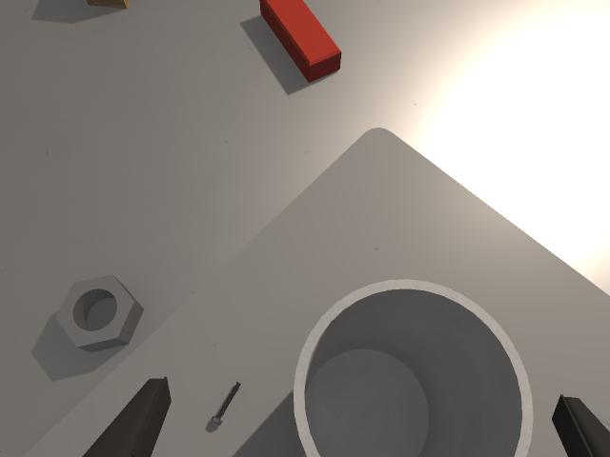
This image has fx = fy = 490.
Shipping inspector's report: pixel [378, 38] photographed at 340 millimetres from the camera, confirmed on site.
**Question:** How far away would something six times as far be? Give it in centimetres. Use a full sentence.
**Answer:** That would be 204 cm.

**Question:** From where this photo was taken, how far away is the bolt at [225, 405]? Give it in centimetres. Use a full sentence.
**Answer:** In camera coordinates, the bolt at [225, 405] has a depth of 24 cm.

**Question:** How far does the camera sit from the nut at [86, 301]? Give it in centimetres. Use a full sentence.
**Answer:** In camera coordinates, the nut at [86, 301] has a depth of 25.6 cm.

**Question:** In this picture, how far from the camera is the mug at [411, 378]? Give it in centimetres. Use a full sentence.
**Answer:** The mug at [411, 378] sits 24.5 cm from the camera.

